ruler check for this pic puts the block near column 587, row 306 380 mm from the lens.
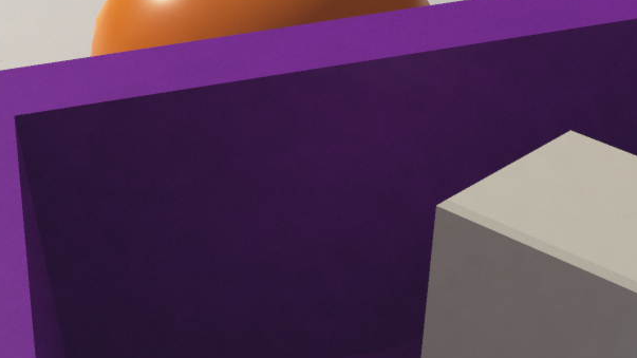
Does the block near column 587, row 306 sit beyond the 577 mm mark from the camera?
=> Nope
